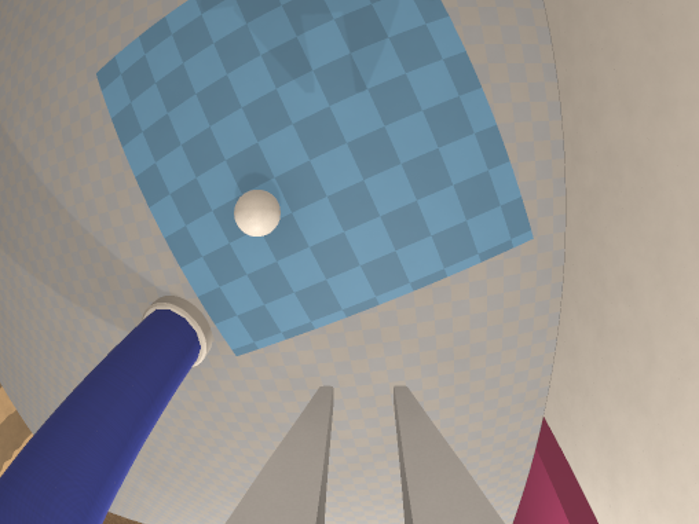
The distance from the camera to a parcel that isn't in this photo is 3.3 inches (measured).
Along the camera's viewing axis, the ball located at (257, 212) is 11.3 inches out.
